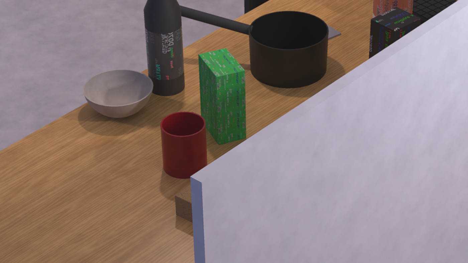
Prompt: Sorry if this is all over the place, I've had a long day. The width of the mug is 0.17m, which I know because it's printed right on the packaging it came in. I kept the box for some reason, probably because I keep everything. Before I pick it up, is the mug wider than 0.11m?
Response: Yes

